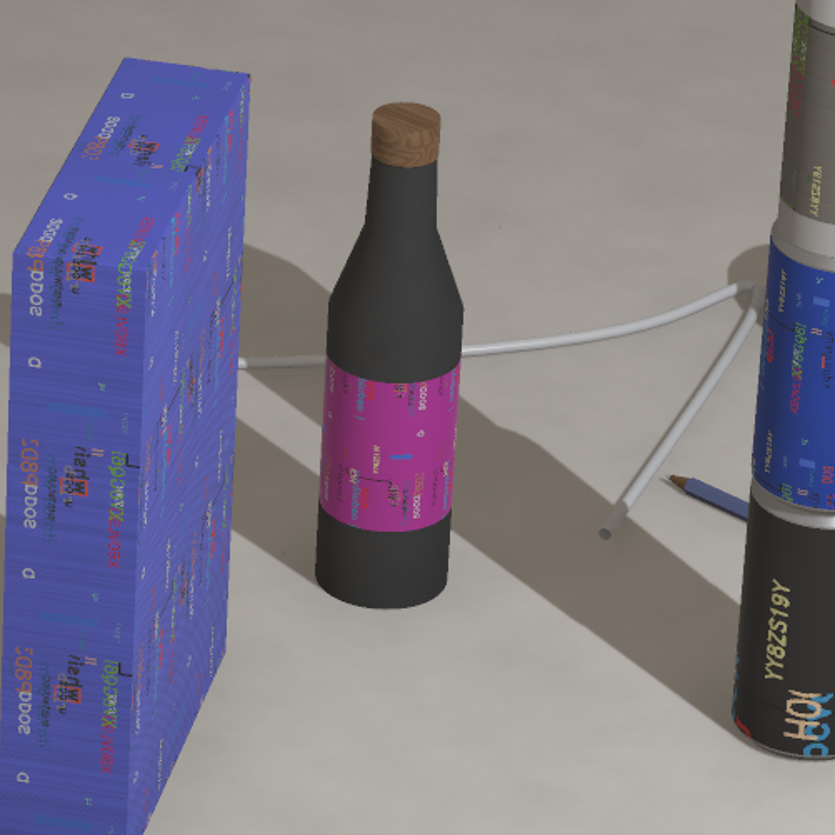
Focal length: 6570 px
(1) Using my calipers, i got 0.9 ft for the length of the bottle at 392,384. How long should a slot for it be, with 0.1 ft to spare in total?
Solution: That comes to 1 ft.
